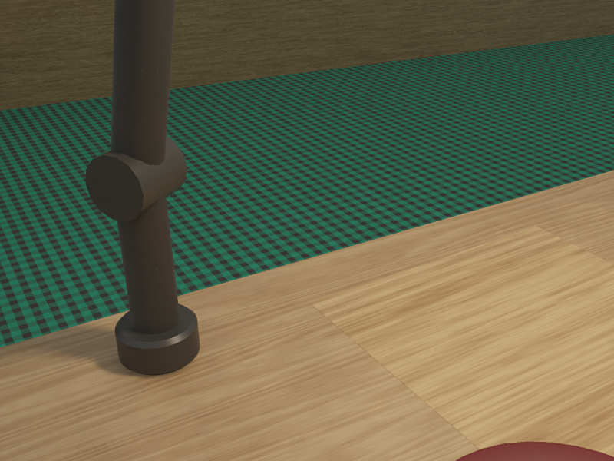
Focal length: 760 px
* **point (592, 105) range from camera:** 335 centimetres
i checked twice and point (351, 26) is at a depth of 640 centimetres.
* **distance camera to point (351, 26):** 640 centimetres
